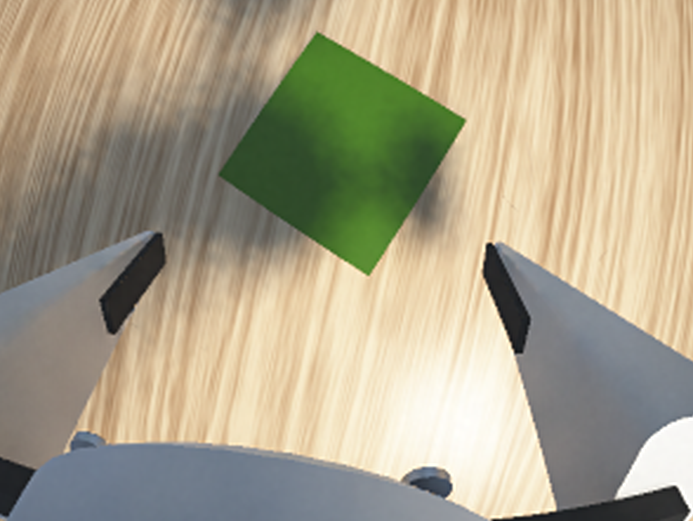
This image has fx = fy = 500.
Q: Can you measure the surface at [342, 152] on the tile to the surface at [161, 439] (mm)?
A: 151 mm.
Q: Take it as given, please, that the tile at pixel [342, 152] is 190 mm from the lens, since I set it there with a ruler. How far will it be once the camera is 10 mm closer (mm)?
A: 180 mm.
